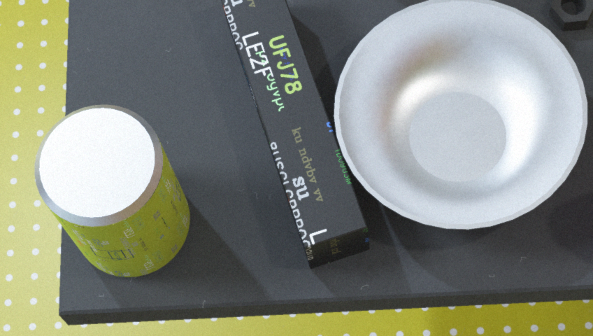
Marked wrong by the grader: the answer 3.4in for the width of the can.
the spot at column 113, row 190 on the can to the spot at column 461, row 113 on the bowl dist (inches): 9.5
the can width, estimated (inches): 2.8
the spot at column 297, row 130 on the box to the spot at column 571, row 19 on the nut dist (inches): 7.8
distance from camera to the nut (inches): 35.4
